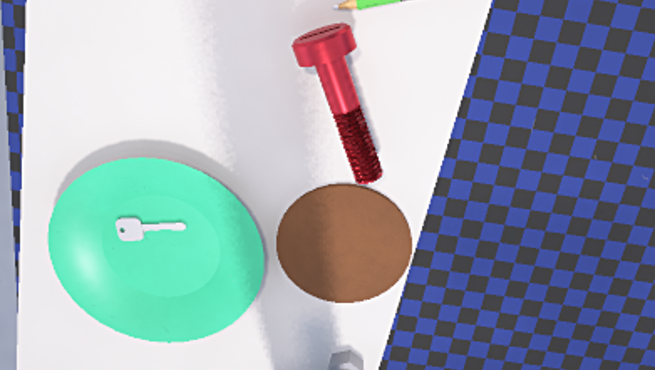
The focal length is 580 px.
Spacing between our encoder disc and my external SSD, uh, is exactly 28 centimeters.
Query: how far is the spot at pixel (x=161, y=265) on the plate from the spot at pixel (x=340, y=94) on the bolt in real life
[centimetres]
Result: Around 19.8 centimeters.
